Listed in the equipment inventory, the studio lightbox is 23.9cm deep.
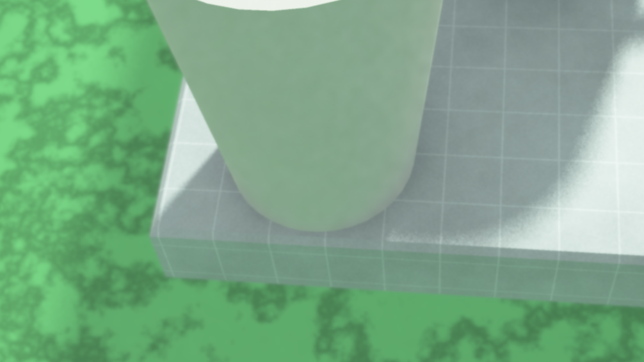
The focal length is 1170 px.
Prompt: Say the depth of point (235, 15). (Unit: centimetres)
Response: 24.2 cm

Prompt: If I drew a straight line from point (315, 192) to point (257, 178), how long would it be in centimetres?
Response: 1.6 cm

